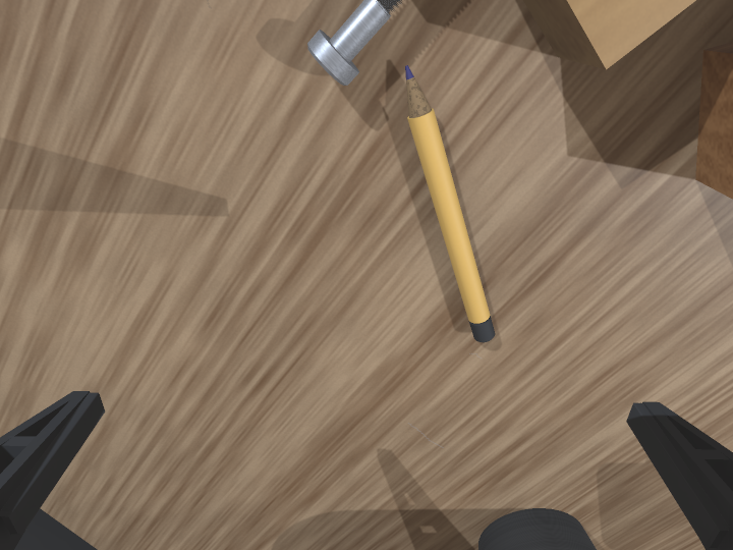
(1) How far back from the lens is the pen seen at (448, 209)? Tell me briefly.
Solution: 0.152 m, roughly.
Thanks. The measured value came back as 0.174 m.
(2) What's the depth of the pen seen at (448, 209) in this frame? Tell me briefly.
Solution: 0.174 m.
